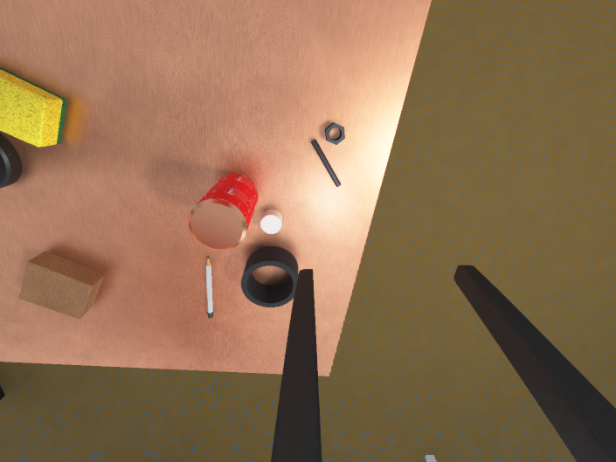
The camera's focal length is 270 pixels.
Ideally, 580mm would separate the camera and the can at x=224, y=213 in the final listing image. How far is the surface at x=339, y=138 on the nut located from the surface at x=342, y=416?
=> 2227mm
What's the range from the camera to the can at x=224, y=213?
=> 299mm
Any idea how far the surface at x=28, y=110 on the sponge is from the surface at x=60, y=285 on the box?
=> 264mm
